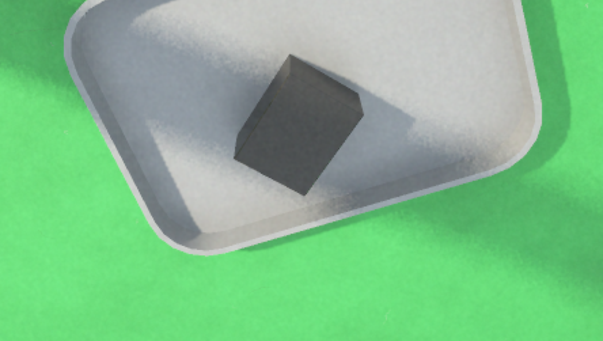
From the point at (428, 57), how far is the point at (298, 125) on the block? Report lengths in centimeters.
6.9
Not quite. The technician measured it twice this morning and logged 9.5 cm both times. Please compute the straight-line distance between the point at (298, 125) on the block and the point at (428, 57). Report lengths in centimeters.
9.5
